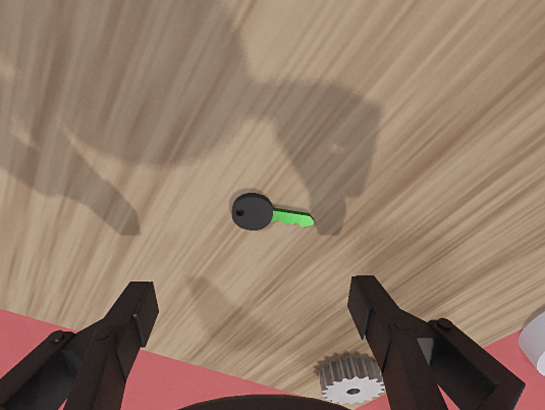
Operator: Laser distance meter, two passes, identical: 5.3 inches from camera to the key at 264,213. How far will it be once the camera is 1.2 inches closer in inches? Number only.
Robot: 4.1
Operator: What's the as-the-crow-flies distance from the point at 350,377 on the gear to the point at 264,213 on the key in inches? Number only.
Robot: 6.2
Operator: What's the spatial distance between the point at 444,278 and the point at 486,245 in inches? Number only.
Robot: 1.1
